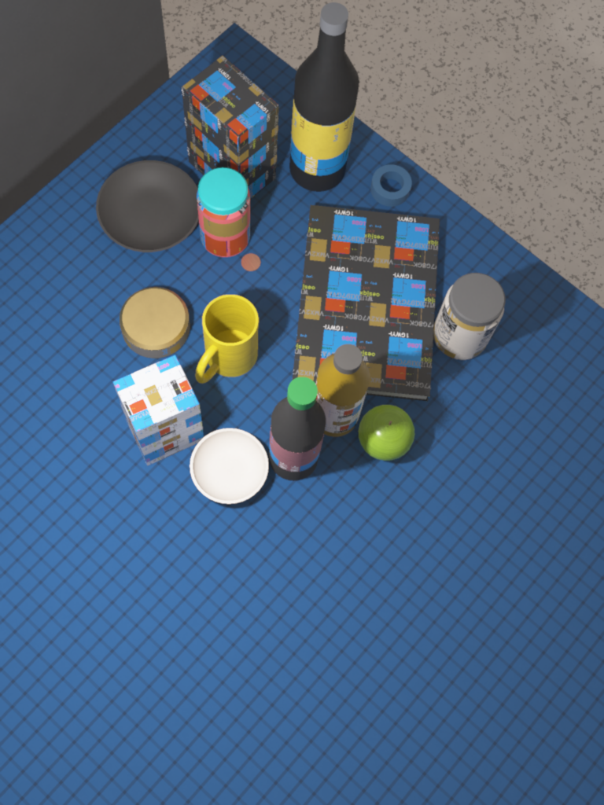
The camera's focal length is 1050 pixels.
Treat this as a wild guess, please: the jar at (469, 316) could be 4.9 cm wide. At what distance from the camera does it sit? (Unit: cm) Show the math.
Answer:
Actual span ≈ 6.9 cm
Edge pixels: (443, 303), (495, 329)
Apparent span = √((495 − 443)² + (329 − 303)²) = 58 px
Distance = focal length × actual span ÷ apparent span = 1050 × 6.9 ÷ 58 = 124.9 cm
